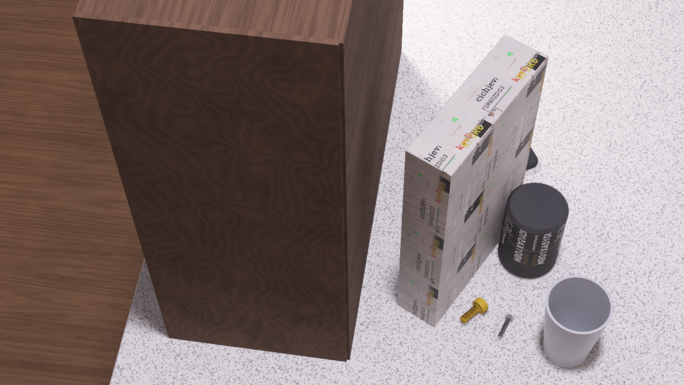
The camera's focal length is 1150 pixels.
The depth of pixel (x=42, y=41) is 254 cm.
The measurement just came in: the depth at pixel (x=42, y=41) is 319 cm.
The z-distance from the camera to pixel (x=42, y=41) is 319 cm.
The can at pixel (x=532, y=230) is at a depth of 168 cm.
